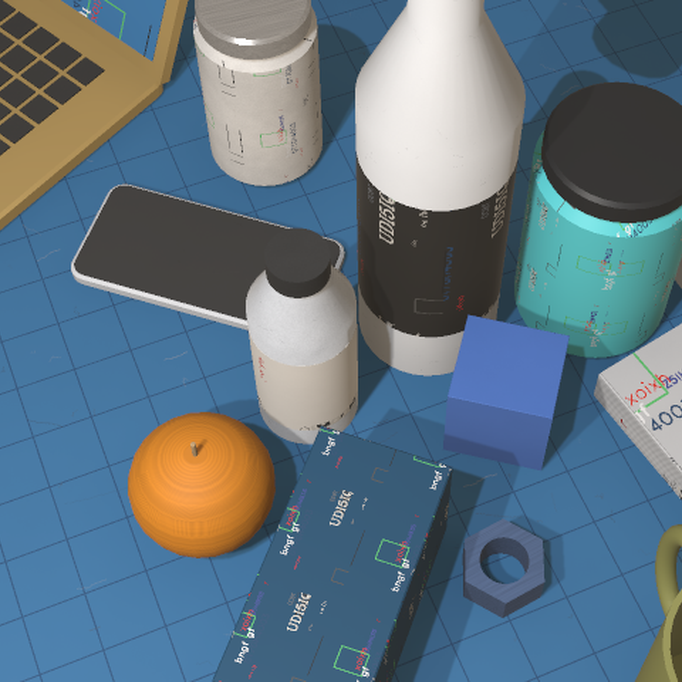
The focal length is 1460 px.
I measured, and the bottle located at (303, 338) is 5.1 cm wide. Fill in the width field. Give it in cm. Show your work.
Real span ~ 5.1 cm (from the question)
No estimate is needed, so the answer is 5.1 cm.
